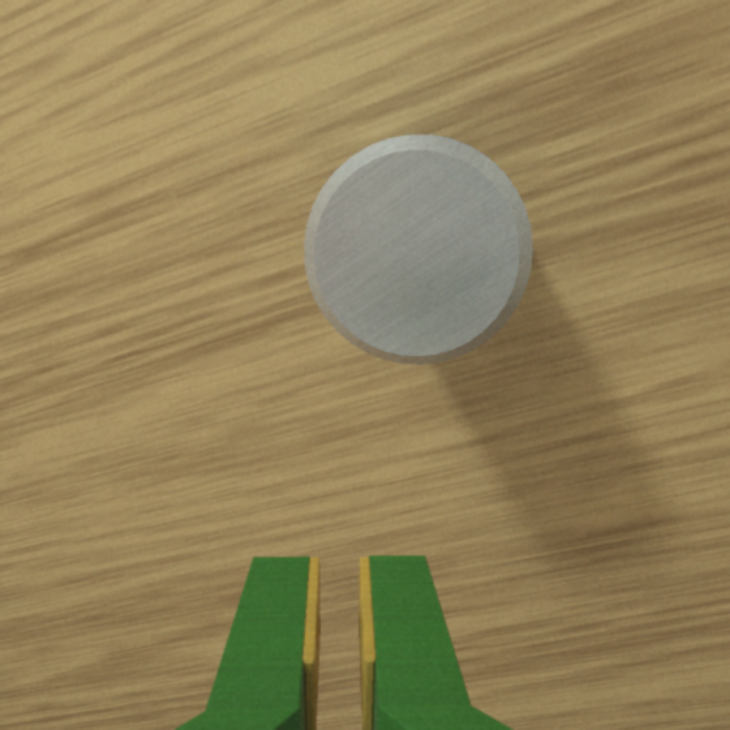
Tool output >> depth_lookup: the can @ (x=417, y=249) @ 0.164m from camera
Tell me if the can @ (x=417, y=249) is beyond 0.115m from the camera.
yes
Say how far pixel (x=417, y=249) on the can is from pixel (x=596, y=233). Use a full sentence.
Measured in 3D, the distance from pixel (x=417, y=249) on the can to pixel (x=596, y=233) is 0.136m.
